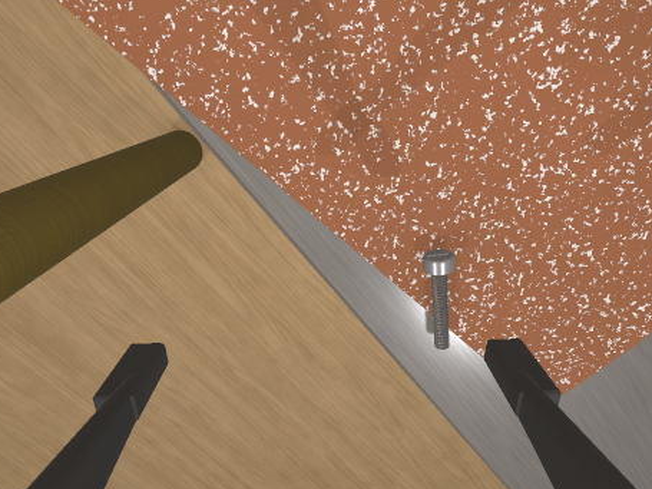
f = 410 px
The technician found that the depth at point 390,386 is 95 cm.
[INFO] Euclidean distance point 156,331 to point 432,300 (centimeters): 88
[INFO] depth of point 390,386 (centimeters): 95
